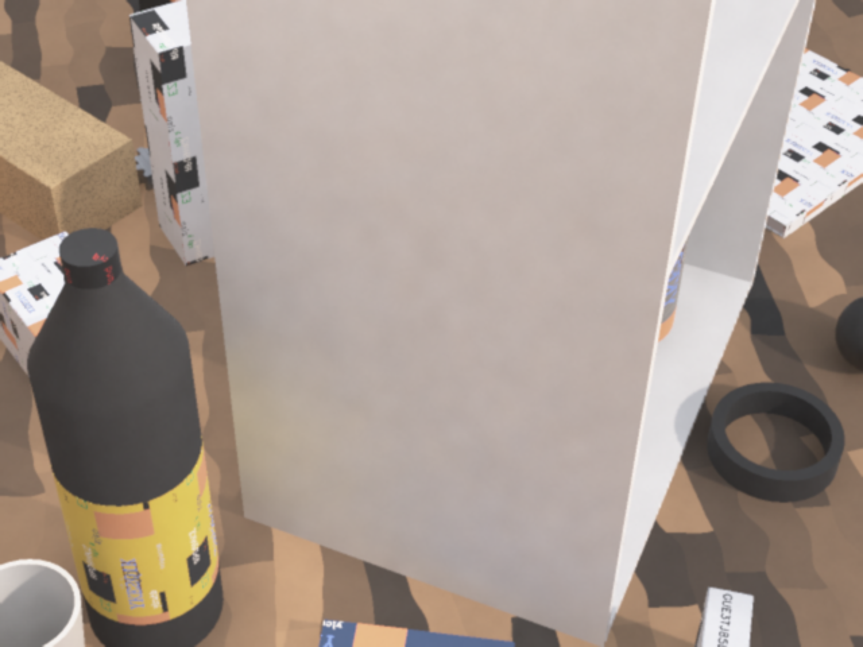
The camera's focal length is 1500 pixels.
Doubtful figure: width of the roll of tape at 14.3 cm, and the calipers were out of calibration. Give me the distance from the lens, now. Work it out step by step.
True size ≈ 9.2 cm
Edges: (712, 421), (838, 463)
Apparent size = sqrt((838 - 712)^2 + (463 - 421)^2) = 133 px
Depth = focal length * true size / apparent size = 1500 * 9.2 / 133 = 103.8 cm
